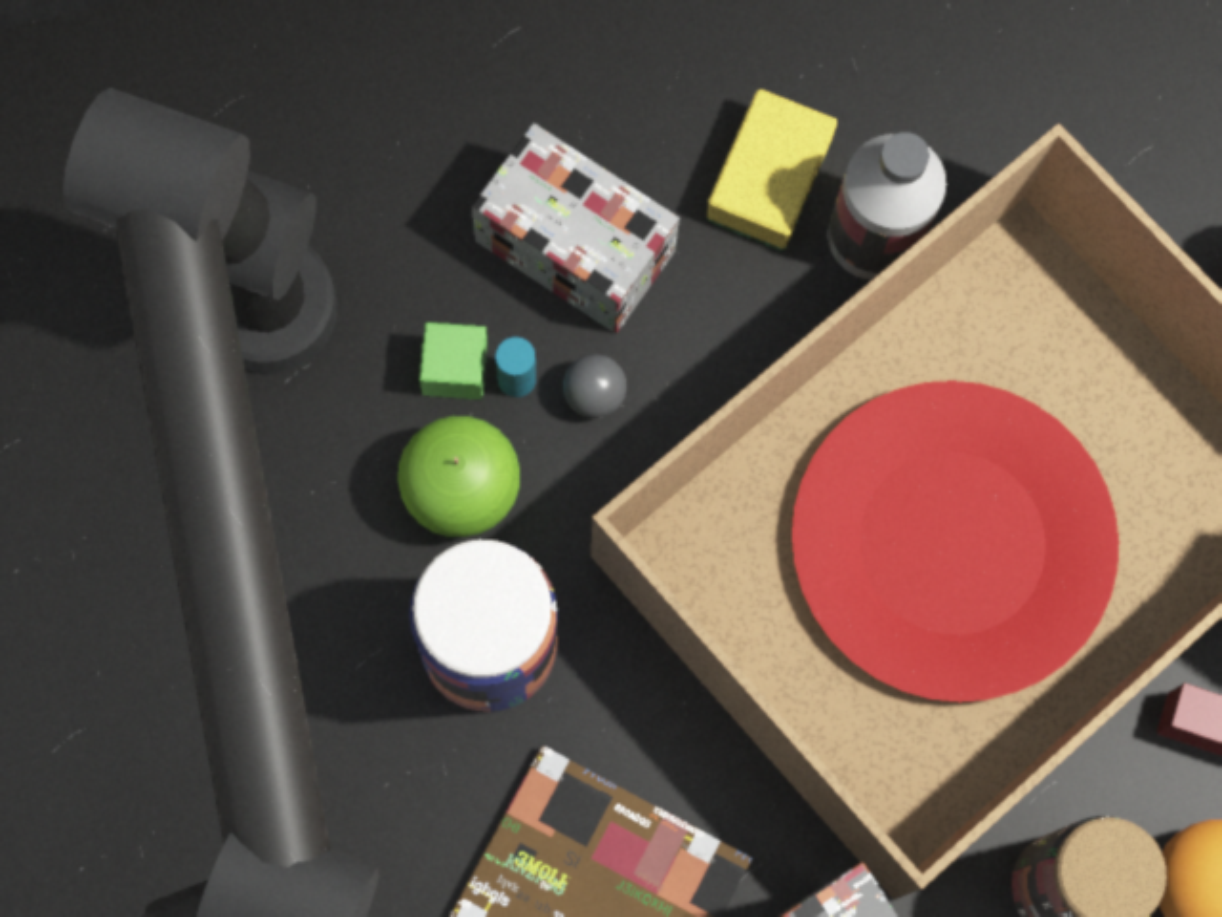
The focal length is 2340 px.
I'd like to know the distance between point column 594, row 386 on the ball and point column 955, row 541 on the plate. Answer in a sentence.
The 3D distance between point column 594, row 386 on the ball and point column 955, row 541 on the plate comes to 0.26 m.
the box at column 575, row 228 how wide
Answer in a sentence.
The box at column 575, row 228 measures 0.13 m across.
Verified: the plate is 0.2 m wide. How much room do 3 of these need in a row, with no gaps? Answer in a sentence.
It works out to 0.6 m.
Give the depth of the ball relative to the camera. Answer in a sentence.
The range from the camera to the ball is 1.43 m.
